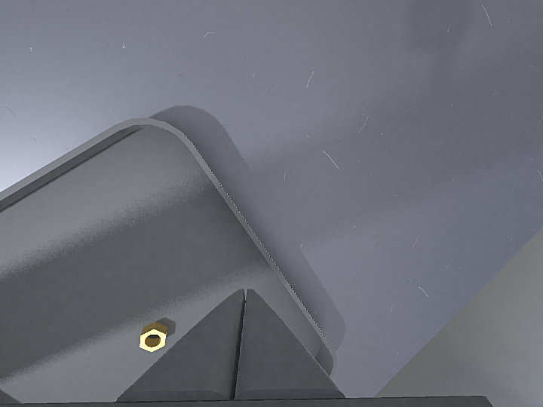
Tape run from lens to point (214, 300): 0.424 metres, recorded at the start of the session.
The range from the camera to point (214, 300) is 0.424 metres.
